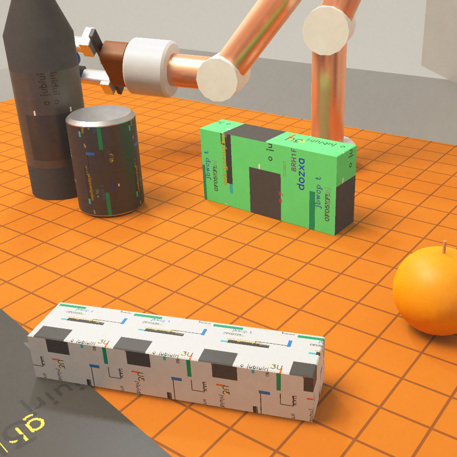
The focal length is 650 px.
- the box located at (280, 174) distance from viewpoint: 680 millimeters.
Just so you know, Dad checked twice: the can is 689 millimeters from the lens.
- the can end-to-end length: 125 millimeters.
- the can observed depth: 689 millimeters.
